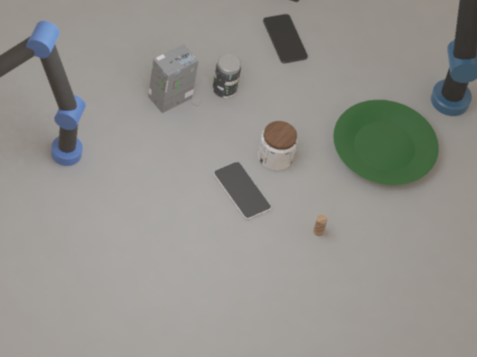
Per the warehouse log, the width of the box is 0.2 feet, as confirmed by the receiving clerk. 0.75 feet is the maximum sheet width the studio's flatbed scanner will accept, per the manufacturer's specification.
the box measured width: 0.2 feet
